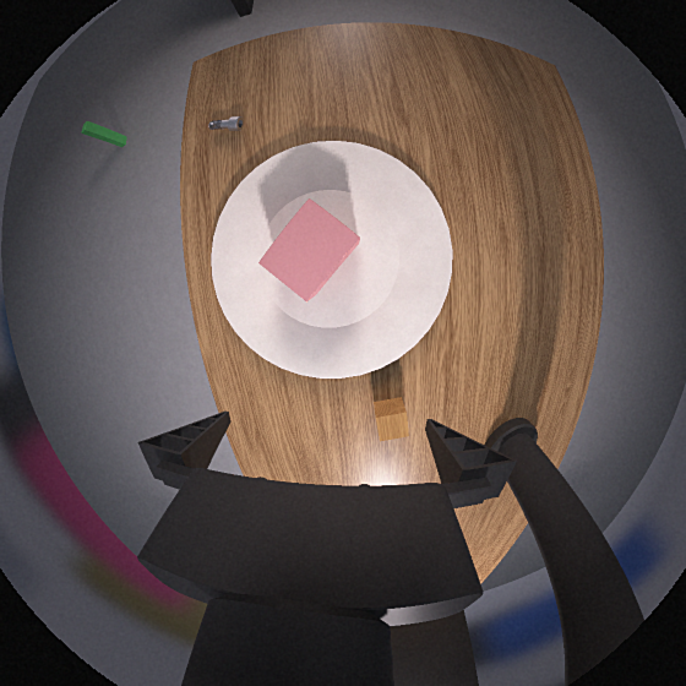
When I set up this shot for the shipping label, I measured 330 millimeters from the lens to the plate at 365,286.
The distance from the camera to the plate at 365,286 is 330 millimeters.
